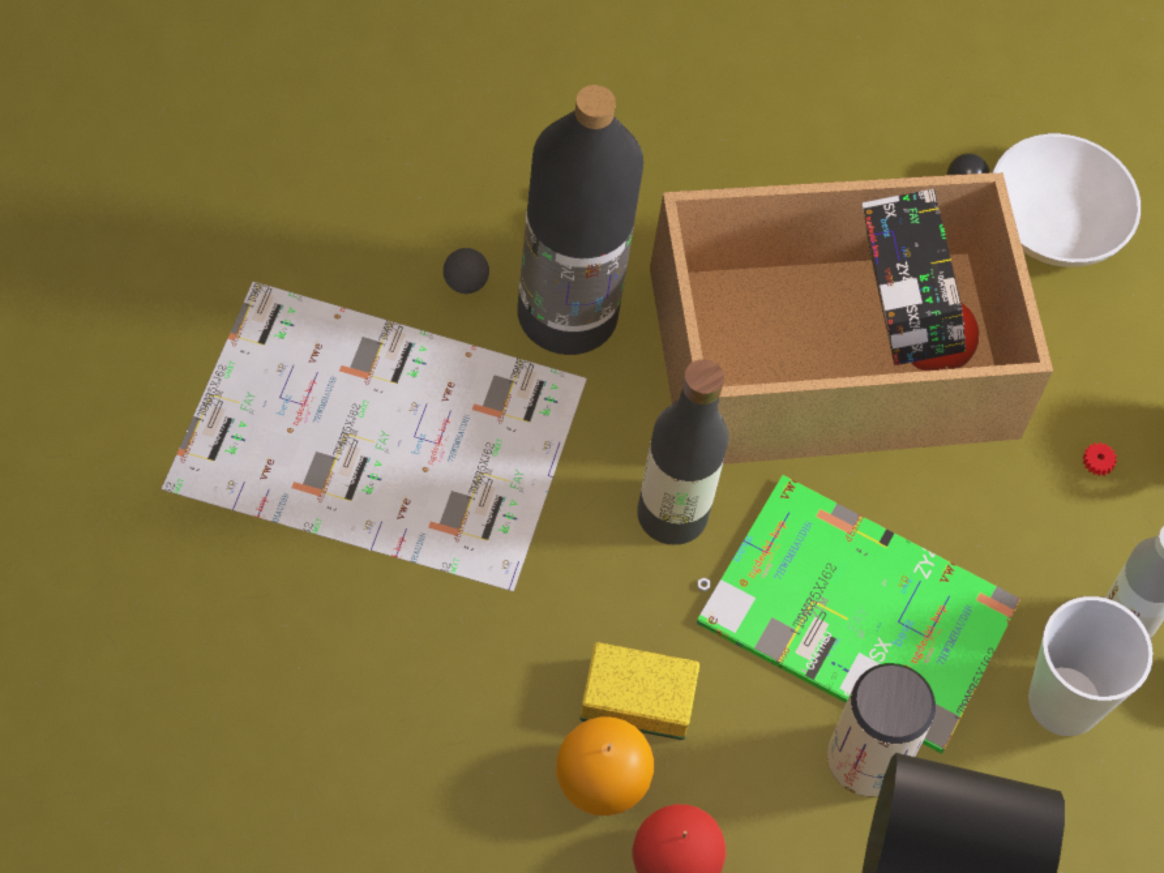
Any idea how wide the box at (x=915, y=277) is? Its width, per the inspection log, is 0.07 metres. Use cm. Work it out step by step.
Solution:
Physical span = 7.0 cm (from the question)
There's nothing to calculate: the width is 7.0 cm.
